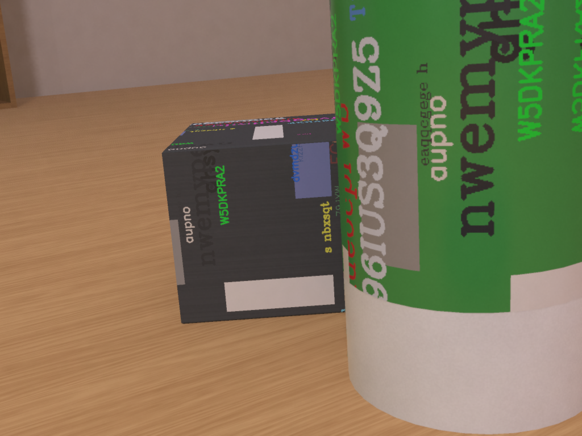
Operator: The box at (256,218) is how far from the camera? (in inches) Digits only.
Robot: 11.8
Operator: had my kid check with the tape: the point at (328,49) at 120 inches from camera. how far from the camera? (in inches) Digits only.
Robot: 120
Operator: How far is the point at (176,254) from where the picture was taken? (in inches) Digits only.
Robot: 12.7
